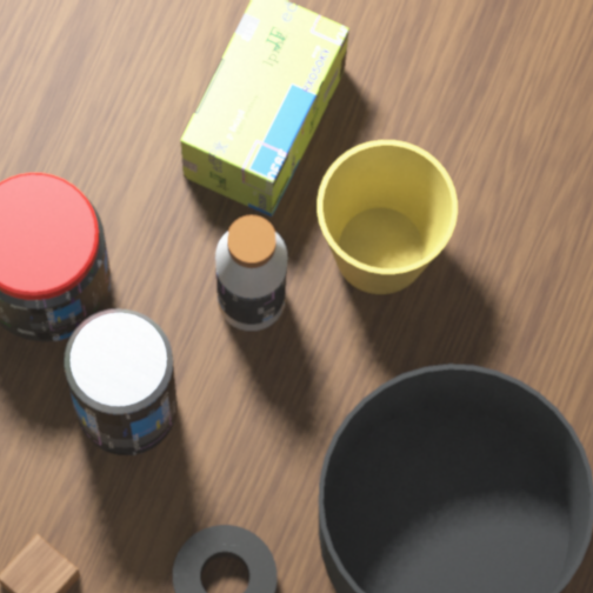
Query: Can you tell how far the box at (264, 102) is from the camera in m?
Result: 1.74
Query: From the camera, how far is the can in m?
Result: 1.64
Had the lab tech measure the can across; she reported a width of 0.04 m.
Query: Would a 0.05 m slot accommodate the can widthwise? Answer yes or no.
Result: Yes.
